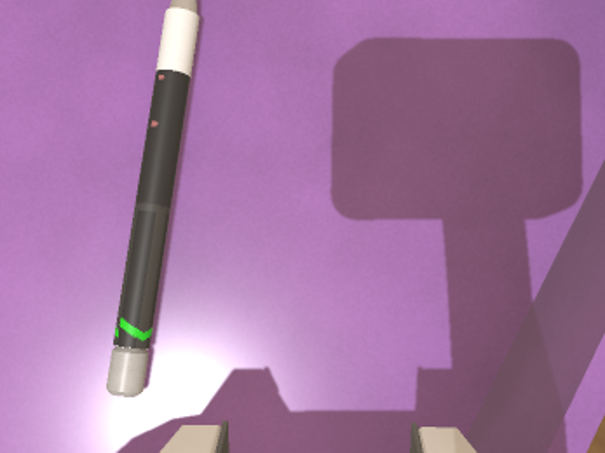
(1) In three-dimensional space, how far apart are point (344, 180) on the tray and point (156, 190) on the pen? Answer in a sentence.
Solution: That's roughly 4.1 cm.
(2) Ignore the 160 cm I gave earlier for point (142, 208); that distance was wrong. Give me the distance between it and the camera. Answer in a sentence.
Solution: I'd say 15.2 cm.
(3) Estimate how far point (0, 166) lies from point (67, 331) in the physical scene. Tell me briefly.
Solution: approx 3.9 cm
